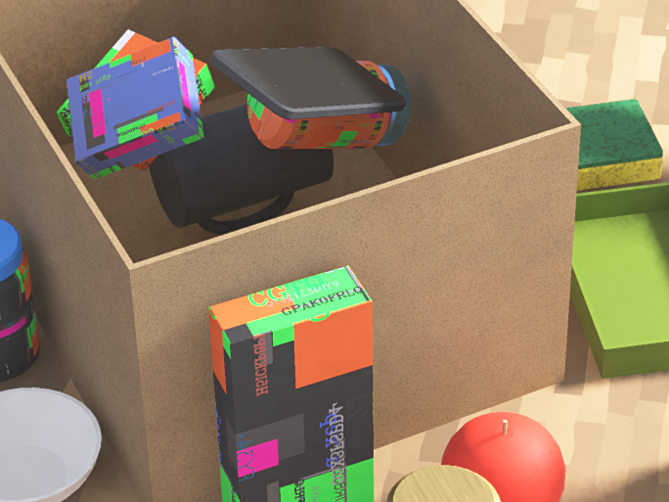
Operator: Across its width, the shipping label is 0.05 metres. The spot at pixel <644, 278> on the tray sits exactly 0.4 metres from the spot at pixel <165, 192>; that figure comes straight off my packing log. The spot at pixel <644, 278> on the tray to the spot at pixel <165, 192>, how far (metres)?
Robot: 0.4 metres
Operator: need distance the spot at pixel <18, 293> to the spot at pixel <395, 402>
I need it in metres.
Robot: 0.3 metres
